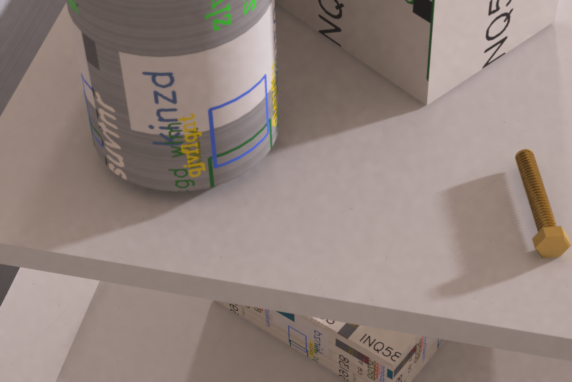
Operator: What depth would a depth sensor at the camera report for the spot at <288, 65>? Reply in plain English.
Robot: It's about 427 millimeters away.
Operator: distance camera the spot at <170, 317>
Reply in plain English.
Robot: 527 millimeters or so.
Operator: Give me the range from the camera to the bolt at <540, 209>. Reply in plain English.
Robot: 368 millimeters or so.
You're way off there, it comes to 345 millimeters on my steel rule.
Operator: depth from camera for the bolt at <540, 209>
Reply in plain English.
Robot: That's 345 millimeters.
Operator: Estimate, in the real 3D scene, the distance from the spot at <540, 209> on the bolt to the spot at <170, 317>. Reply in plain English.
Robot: I get 196 millimeters.
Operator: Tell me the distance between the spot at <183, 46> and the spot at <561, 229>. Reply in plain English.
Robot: 114 millimeters
